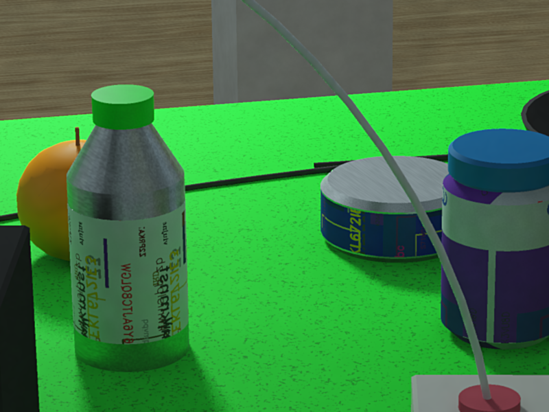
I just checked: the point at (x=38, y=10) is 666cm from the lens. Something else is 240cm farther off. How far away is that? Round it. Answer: 906cm
